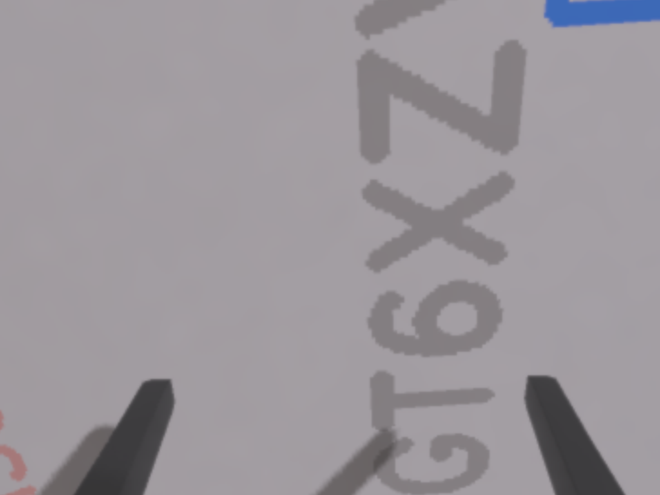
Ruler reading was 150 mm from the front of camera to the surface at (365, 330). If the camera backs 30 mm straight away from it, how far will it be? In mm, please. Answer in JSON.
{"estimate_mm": 180}
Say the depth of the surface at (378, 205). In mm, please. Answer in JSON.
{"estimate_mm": 135}
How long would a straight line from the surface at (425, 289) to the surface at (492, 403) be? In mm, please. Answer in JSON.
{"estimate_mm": 39}
